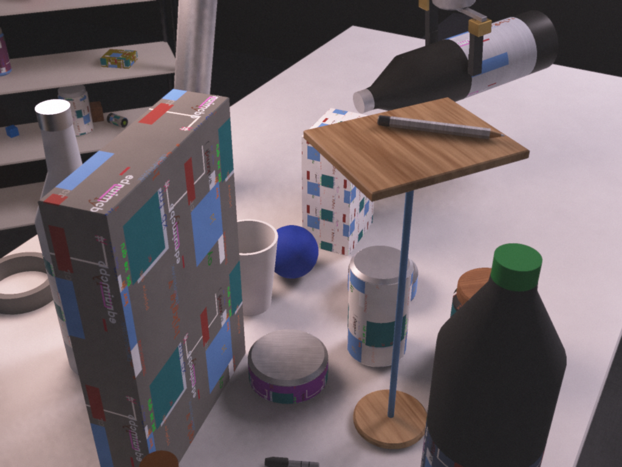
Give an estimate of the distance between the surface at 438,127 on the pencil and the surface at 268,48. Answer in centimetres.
~295 cm
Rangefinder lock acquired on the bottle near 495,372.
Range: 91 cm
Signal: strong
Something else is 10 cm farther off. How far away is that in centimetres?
101 cm
